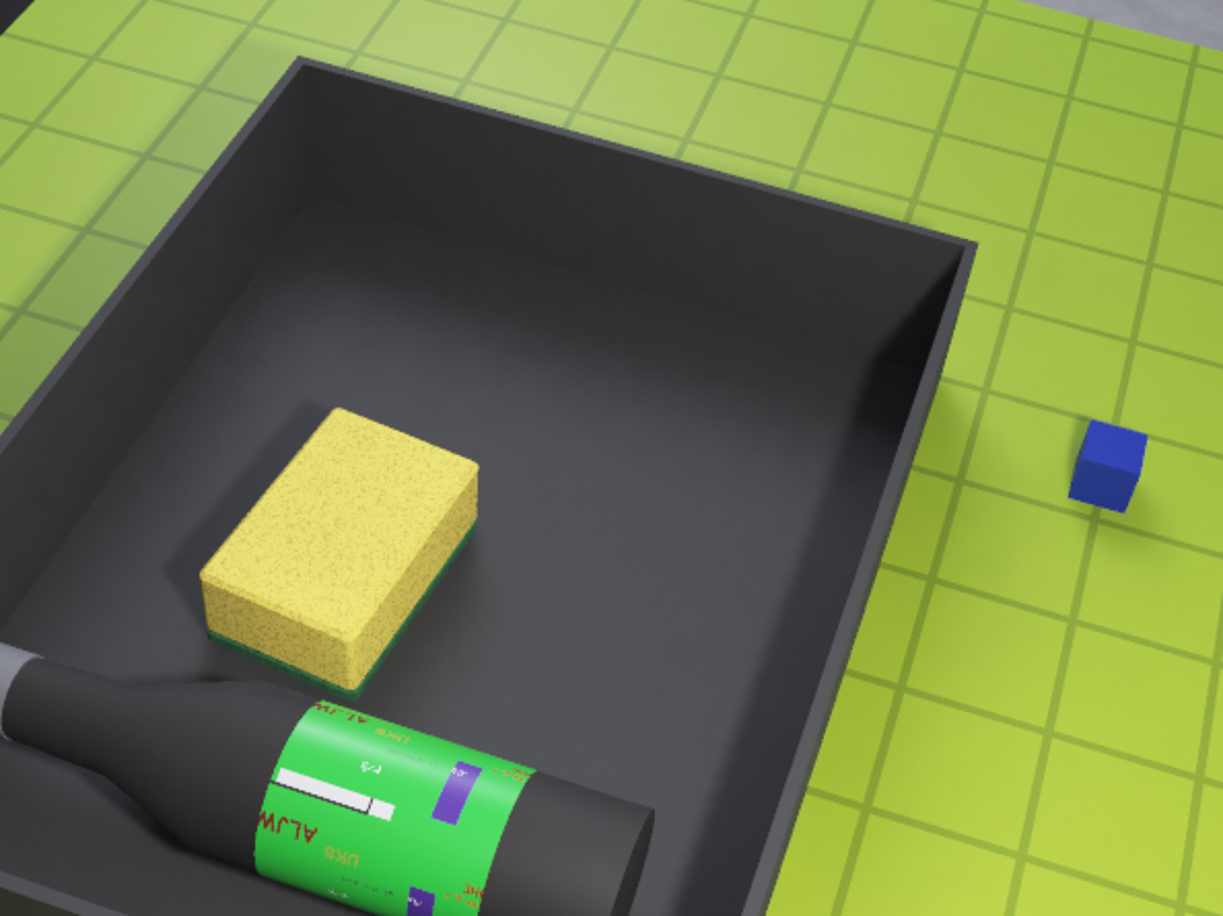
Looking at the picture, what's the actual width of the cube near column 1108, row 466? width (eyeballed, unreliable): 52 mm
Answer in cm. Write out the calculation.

Distance from the camera ~ 78.0 cm
Edges: (1077, 457), (1140, 475)
Span in the image = sqrt((1140 - 1077)**2 + (475 - 457)**2) = 66 px
Focal length ~ 1930 px
Actual span = distance from the camera * span in the image / focal length = 78.0 * 66 / 1930 = 2.7 cm
